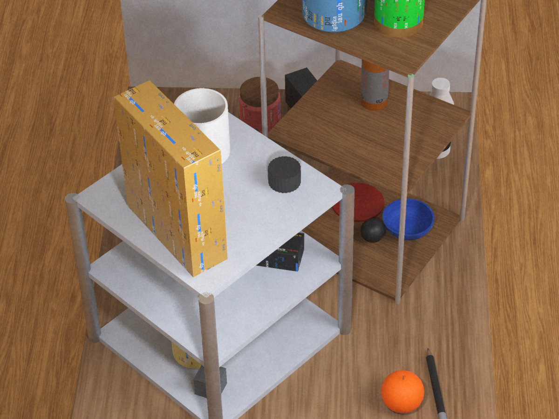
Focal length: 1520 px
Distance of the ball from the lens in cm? 245 centimeters
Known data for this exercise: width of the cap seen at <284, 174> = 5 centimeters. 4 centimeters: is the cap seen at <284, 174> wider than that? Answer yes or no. yes
